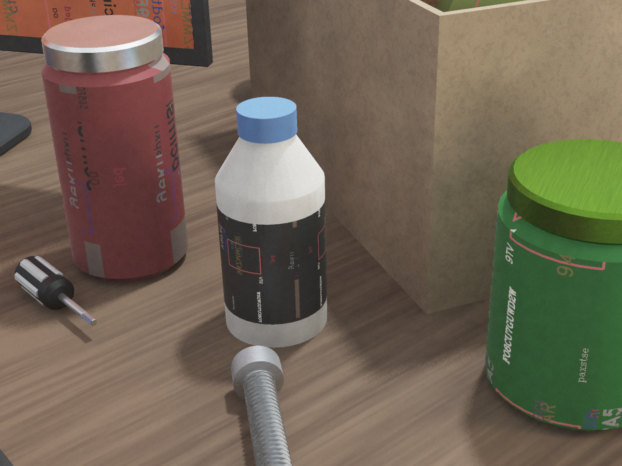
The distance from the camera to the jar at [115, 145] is 51.7 cm.
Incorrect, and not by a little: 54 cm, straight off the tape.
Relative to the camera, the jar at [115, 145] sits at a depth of 54 cm.
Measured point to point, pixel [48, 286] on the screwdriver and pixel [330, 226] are 19.7 cm apart.
